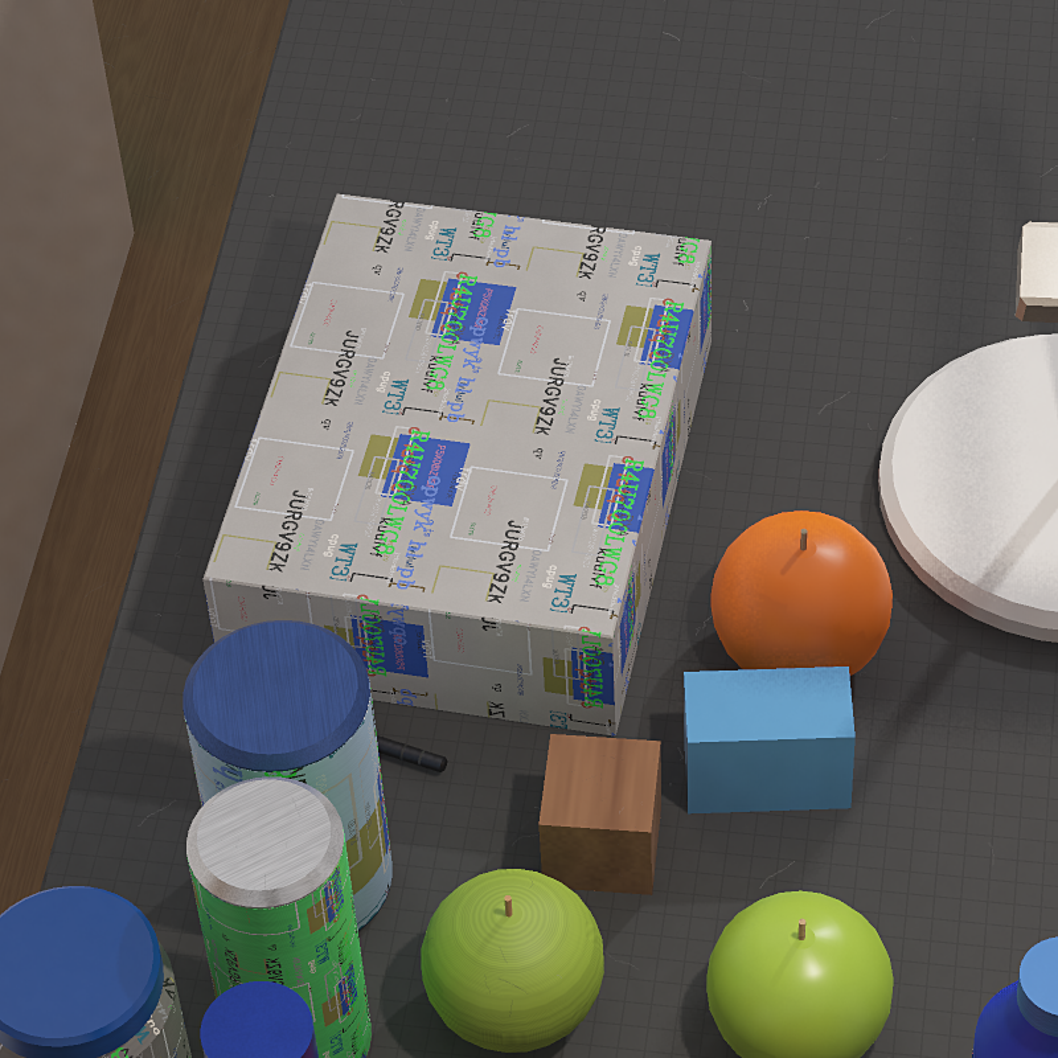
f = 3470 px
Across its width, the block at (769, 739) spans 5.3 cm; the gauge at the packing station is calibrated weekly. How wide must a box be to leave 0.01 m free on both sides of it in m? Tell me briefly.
That would be 0.073 m.
